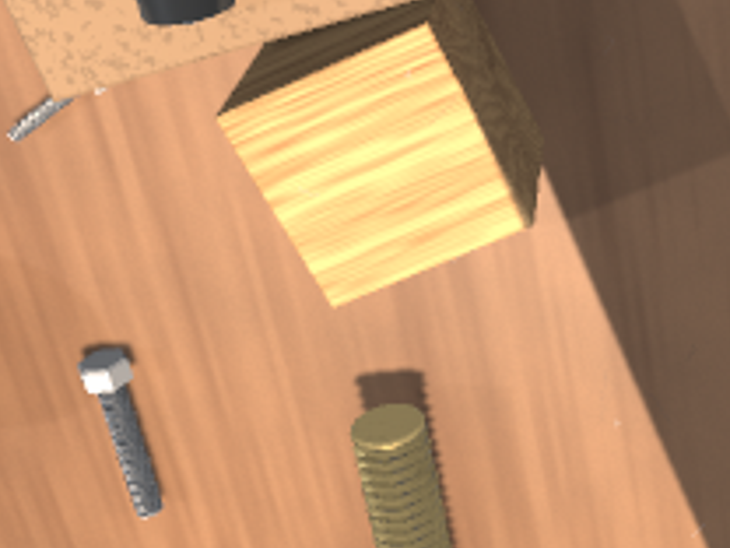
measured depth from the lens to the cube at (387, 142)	24.2 cm
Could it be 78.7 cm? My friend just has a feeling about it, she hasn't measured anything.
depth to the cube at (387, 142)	24.2 cm
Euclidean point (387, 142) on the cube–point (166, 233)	7.5 cm
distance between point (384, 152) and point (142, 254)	8 cm
